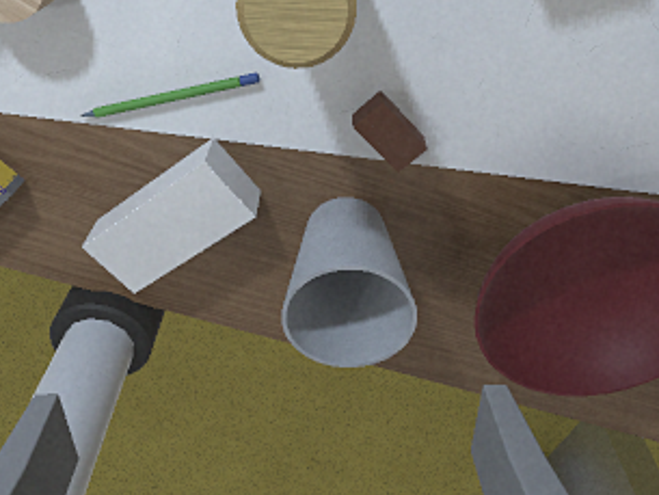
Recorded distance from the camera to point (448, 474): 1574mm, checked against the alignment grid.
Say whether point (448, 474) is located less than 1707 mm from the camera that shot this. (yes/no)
Yes.

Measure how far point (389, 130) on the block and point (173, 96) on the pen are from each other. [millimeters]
134 mm.

